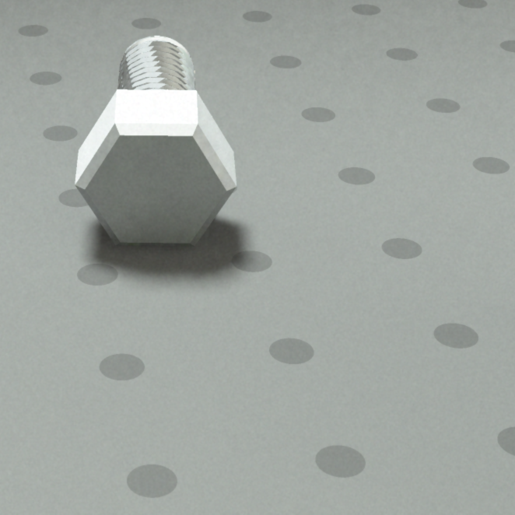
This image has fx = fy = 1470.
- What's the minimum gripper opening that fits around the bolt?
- About 2.8 cm
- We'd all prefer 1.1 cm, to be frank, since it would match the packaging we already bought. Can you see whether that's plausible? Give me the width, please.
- About 2.8 cm
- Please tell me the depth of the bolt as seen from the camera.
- About 25.6 cm
